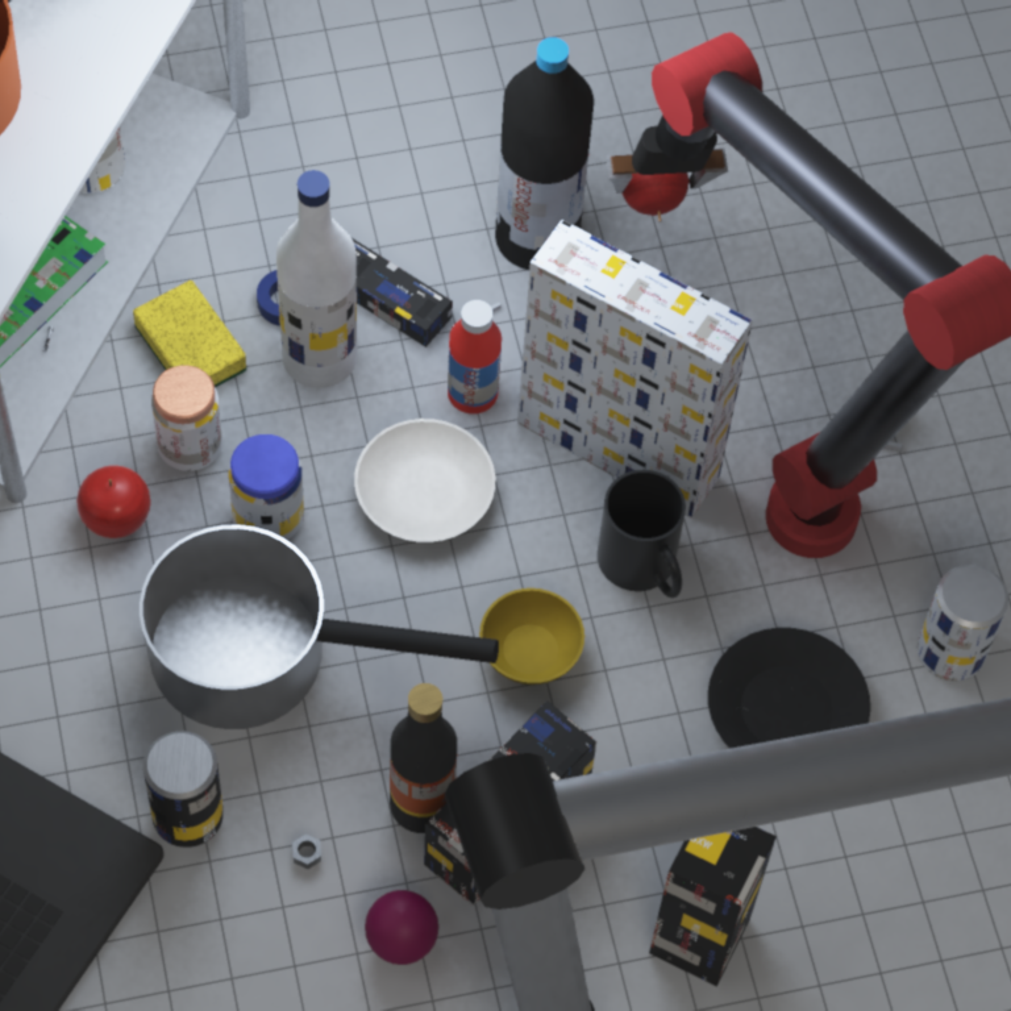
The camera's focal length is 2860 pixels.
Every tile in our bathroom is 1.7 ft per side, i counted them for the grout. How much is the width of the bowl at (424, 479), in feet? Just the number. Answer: 0.4
